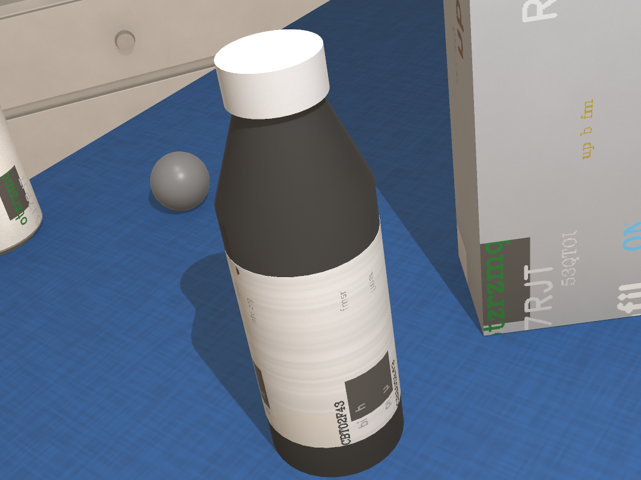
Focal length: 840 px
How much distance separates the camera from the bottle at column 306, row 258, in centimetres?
The bottle at column 306, row 258 is at a depth of 23.7 centimeters.
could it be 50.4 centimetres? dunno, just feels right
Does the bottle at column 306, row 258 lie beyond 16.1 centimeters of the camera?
yes
